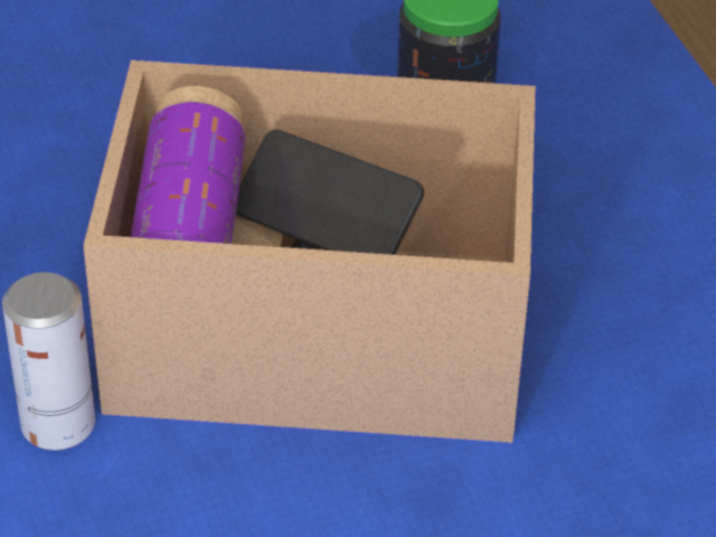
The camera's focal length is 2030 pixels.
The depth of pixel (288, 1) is 6.1 ft.
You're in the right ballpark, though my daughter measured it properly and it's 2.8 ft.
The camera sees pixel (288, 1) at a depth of 2.8 ft.
